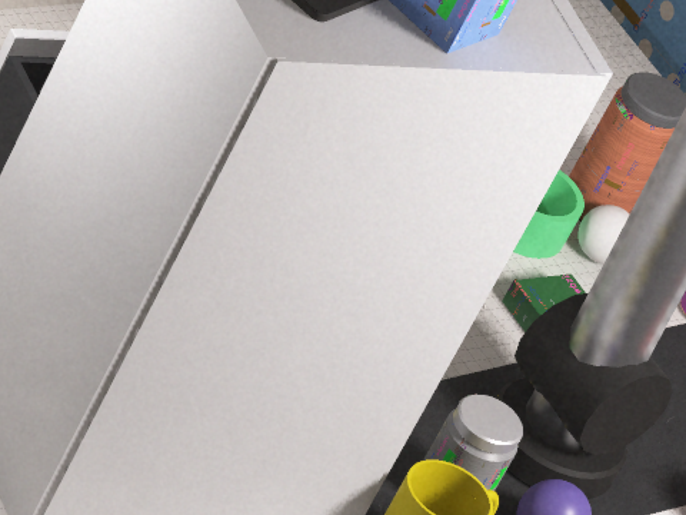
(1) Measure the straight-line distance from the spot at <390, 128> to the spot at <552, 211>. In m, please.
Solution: 0.87 m.
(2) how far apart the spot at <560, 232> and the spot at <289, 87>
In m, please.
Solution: 0.92 m.
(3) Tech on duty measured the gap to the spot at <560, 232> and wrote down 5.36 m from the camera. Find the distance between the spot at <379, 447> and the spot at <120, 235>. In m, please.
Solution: 0.36 m.
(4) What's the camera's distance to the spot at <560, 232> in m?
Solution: 5.36 m.
